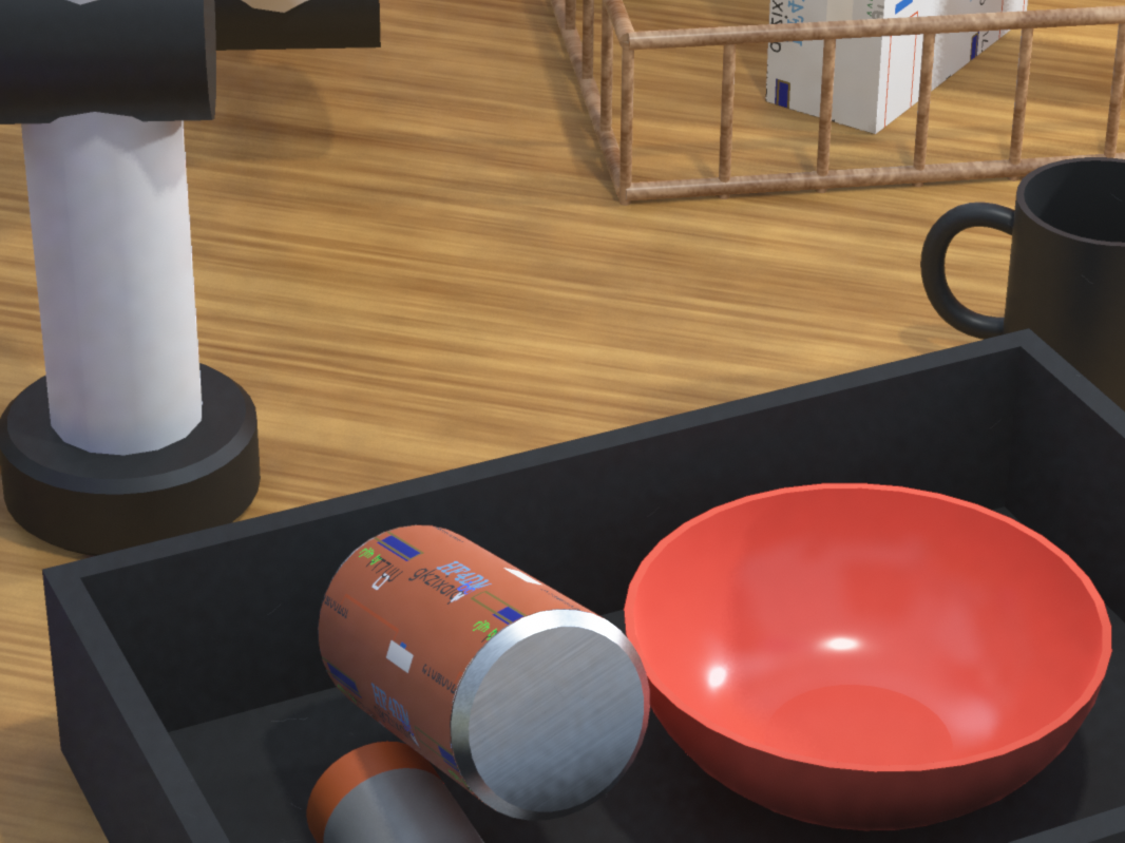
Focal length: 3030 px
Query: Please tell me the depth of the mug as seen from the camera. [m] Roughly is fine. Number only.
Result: 1.18
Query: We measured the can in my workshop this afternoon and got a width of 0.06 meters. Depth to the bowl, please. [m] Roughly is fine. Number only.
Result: 1.01
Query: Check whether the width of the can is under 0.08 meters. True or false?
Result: True.
